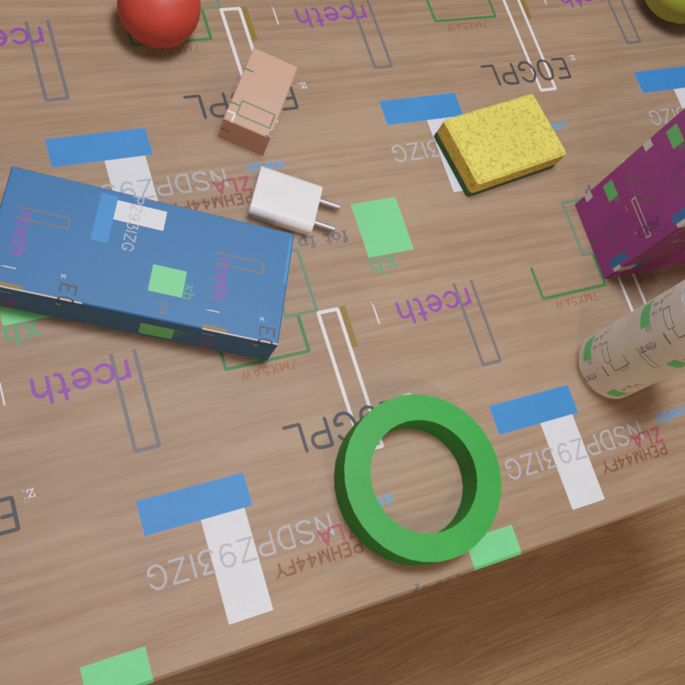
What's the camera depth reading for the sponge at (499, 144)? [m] Approx. 0.692 m.
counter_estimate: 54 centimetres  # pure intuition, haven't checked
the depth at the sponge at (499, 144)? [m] Approx. 0.692 m.
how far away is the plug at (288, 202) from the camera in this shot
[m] Approx. 0.631 m.
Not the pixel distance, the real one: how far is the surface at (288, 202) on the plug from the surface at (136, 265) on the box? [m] Approx. 0.128 m.
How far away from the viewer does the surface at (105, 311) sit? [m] Approx. 0.549 m.
